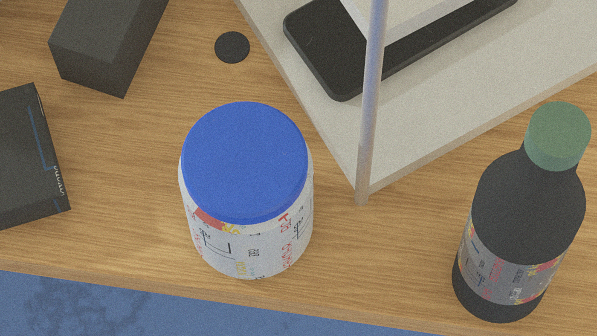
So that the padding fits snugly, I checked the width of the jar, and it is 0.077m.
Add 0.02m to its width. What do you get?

0.097m.

